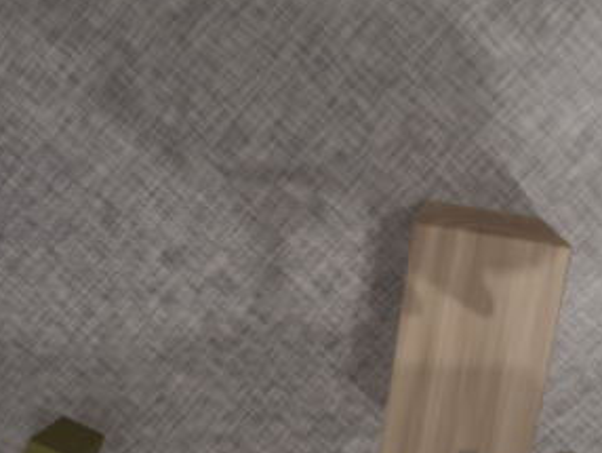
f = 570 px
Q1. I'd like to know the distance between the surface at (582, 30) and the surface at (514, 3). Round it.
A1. That's roughly 3 cm.

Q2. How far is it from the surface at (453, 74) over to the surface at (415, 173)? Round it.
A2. Estimated: 4 cm.

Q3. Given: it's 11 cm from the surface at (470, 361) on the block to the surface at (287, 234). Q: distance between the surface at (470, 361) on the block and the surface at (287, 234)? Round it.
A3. I get 11 cm.

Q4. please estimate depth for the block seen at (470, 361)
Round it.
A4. It's 17 cm away.

